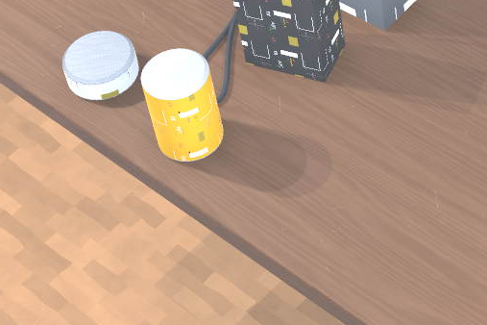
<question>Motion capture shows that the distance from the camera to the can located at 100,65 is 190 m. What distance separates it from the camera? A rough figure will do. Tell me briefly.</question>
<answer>190 m can't be right. It looks like about 1.8 m.</answer>
